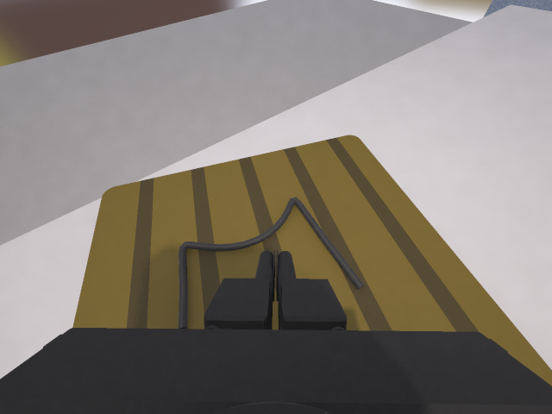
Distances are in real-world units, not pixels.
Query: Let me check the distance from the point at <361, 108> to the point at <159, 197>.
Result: Going straight from the point at <361, 108> to the point at <159, 197> covers 27.1 centimeters.
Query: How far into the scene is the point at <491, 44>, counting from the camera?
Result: Seen from the camera, the point at <491, 44> lies at a depth of 40.6 centimeters.
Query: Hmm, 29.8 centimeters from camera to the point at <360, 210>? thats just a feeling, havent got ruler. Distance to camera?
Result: Along the camera's viewing axis, the point at <360, 210> is 20 centimeters out.
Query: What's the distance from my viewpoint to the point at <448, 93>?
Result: The range from the camera to the point at <448, 93> is 31.4 centimeters.
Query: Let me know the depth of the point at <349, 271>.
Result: Seen from the camera, the point at <349, 271> lies at a depth of 16.3 centimeters.
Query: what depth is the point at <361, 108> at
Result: The range from the camera to the point at <361, 108> is 30 centimeters.
